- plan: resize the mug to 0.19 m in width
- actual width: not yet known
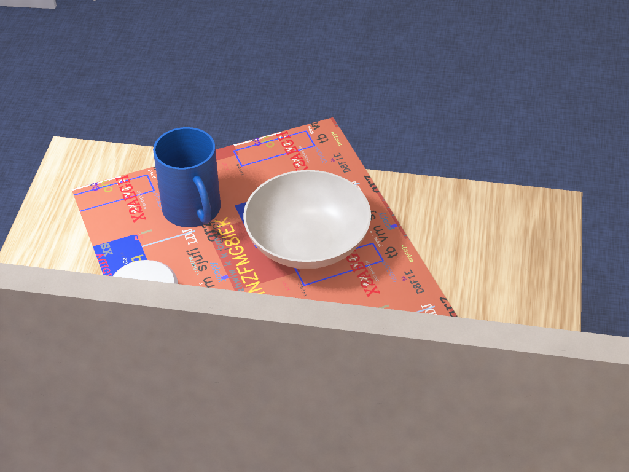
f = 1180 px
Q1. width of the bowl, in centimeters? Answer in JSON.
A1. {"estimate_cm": 16}

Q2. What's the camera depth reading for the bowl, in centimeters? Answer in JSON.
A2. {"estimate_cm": 157}

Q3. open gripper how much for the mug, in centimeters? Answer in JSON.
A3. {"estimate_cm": 8}

